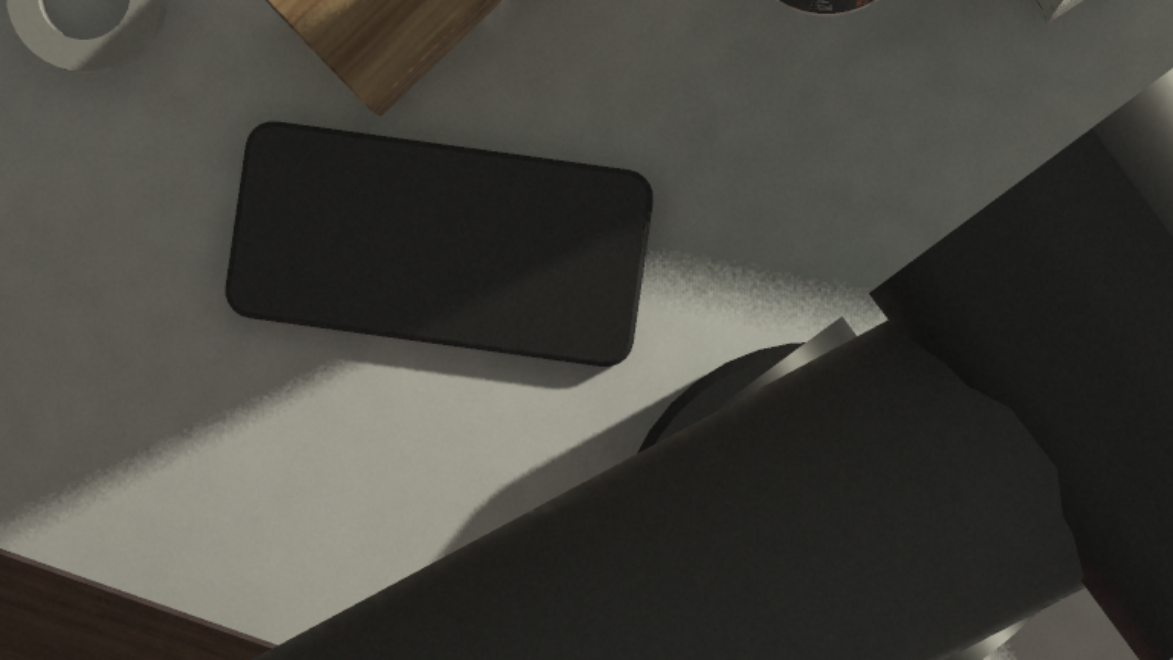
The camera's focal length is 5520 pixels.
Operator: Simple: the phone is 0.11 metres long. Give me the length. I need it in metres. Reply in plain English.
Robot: The stated value is 0.11 metres.
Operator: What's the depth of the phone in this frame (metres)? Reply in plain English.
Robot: Depth: 1.48 metres.
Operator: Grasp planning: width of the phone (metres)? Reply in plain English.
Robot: 0.05 metres
